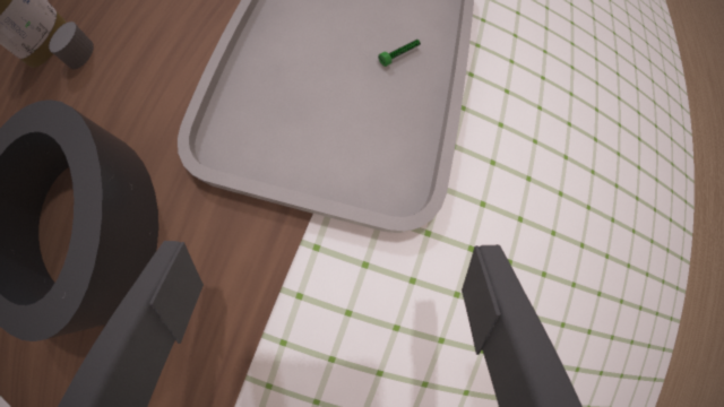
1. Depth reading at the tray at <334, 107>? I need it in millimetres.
160
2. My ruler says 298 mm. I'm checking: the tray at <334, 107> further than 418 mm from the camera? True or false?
false
